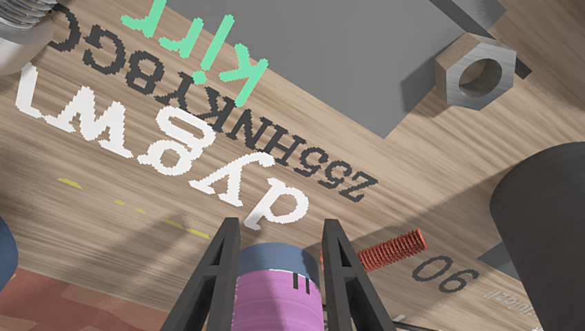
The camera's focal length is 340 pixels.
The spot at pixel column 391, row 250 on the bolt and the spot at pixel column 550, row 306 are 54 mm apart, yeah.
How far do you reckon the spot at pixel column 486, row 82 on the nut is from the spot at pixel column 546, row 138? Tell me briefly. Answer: Straight line: 42 mm.
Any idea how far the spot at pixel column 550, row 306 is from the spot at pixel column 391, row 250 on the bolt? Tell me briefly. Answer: Straight line: 54 mm.
